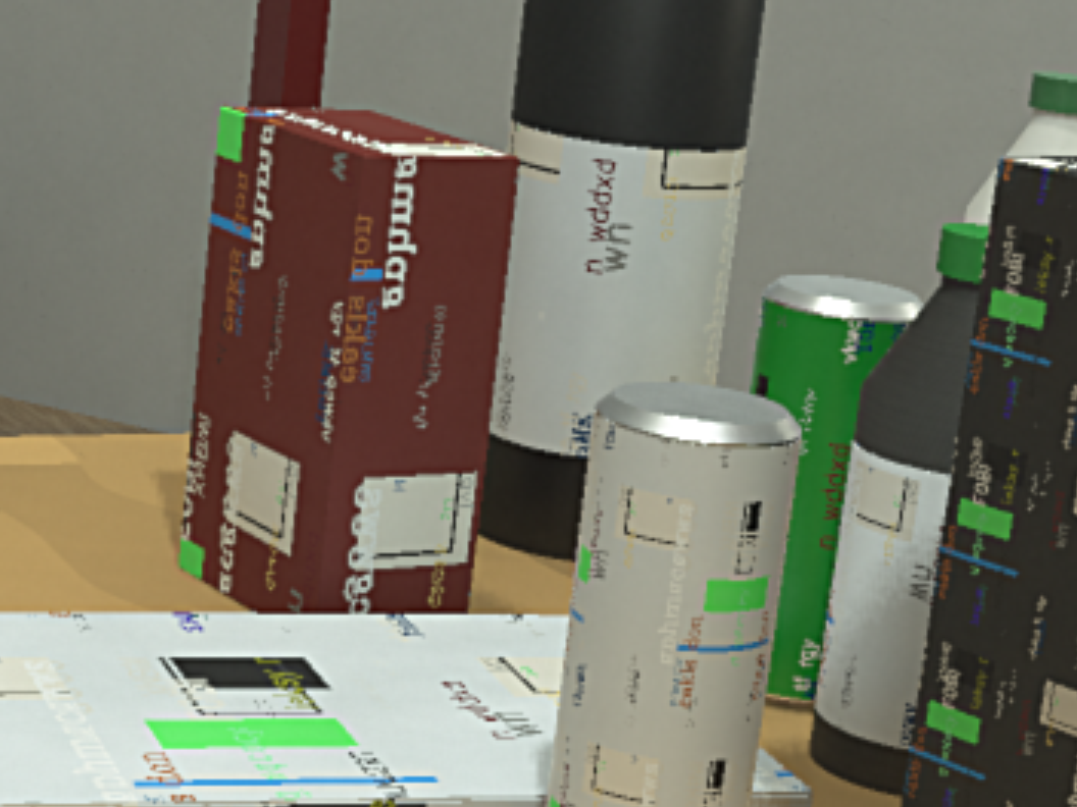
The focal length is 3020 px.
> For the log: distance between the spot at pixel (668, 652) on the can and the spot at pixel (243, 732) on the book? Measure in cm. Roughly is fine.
15
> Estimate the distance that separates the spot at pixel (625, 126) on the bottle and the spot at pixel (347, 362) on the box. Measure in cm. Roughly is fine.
18
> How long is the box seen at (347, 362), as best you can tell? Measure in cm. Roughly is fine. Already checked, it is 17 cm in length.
17
